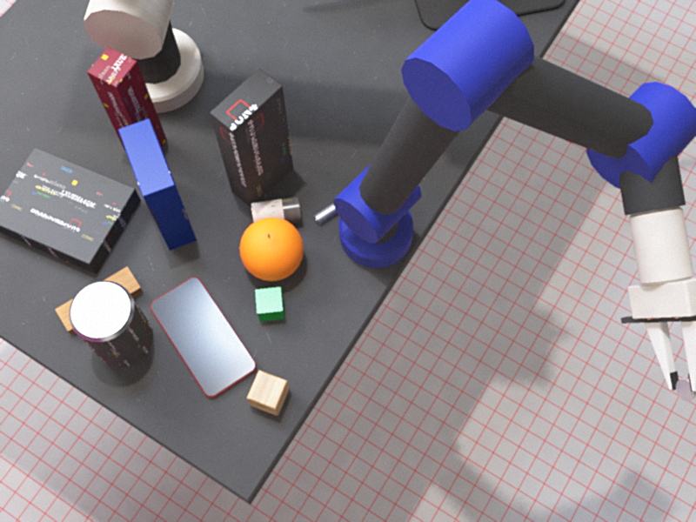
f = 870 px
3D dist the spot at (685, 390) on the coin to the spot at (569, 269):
1147 millimeters.
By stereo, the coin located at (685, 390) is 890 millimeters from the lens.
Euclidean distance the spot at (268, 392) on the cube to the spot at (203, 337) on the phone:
128 millimeters.
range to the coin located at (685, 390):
890 millimeters.
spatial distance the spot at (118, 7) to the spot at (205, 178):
271 millimeters.
